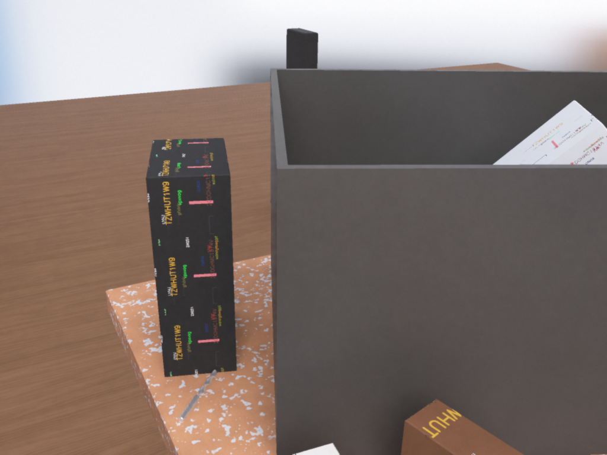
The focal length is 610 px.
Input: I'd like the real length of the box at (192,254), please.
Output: 198 mm
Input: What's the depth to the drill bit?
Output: 487 mm
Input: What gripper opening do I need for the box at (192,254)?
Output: 60 mm
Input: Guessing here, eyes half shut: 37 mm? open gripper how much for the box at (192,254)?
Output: 60 mm
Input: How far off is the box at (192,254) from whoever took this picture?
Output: 472 mm
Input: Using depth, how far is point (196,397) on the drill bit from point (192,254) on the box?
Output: 116 mm
